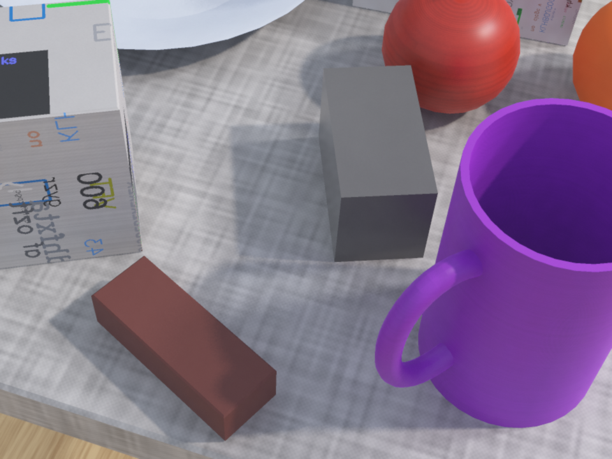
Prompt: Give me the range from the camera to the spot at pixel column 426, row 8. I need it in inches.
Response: about 18.6 in

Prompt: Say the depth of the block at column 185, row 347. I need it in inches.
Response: about 15.8 in

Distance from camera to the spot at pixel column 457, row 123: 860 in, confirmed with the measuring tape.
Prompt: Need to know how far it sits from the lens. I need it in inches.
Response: I think there's been a mix-up: it looks like 20.1 in, not 860 in.

